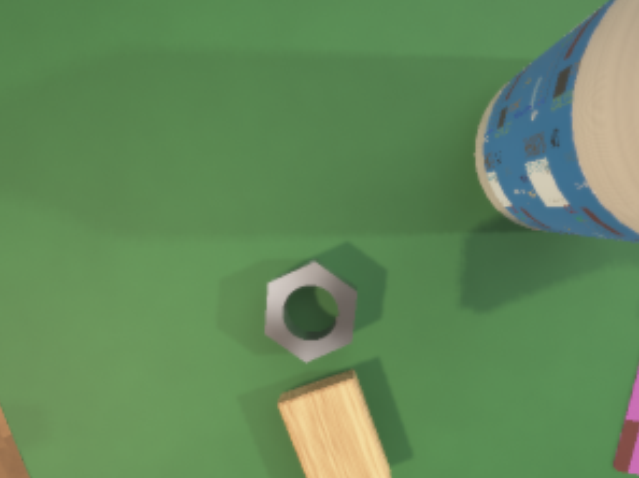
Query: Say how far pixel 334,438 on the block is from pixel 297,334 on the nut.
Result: ~4.2 centimetres
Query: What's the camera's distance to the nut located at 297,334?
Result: ~23.1 centimetres
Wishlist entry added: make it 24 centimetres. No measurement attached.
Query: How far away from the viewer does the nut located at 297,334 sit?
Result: ~23.1 centimetres
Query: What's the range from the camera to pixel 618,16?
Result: ~12.3 centimetres
